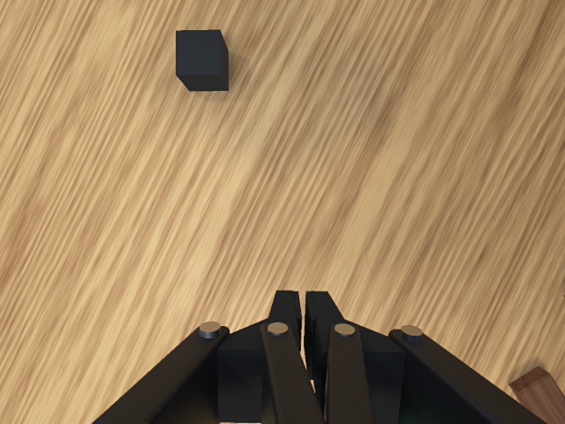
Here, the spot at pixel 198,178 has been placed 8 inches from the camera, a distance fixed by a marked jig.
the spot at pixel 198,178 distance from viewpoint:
8 inches.
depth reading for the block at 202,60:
7 inches.
